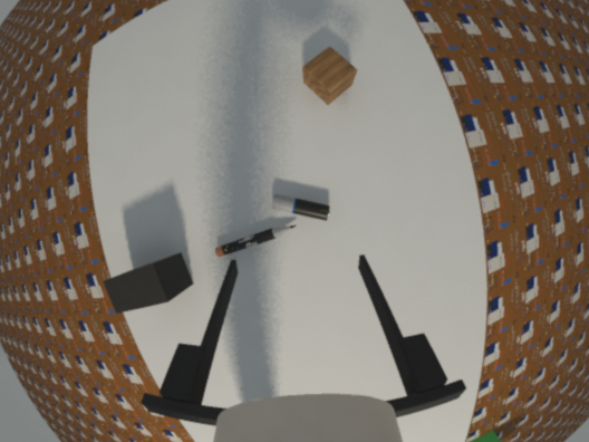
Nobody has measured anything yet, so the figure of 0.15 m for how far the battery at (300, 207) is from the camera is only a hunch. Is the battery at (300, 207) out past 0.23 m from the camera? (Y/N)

Y

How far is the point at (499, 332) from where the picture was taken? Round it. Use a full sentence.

The camera sees the point at (499, 332) at a depth of 0.91 m.

